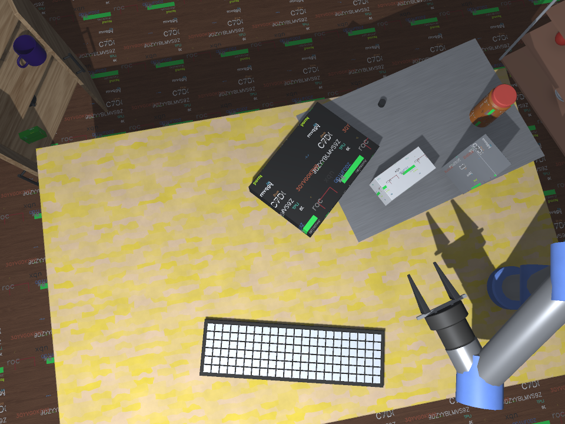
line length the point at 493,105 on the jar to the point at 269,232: 0.622m
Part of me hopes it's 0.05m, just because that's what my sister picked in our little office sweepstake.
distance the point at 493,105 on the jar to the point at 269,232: 0.622m
